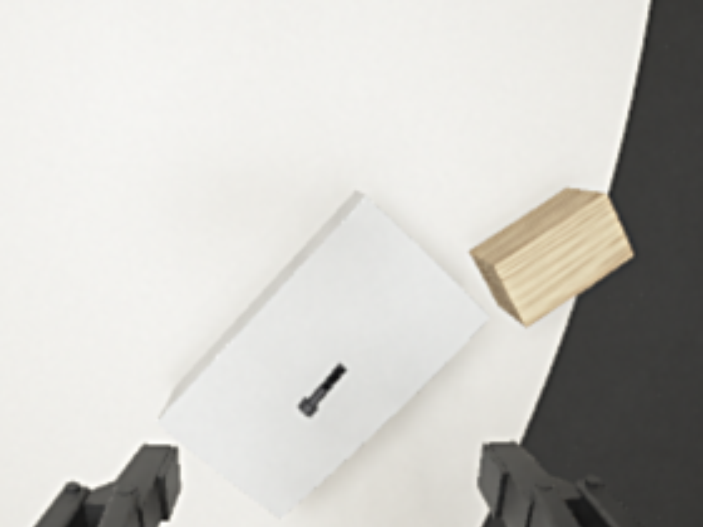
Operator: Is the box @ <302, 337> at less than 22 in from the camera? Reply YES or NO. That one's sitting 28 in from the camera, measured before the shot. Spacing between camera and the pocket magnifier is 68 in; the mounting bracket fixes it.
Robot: NO
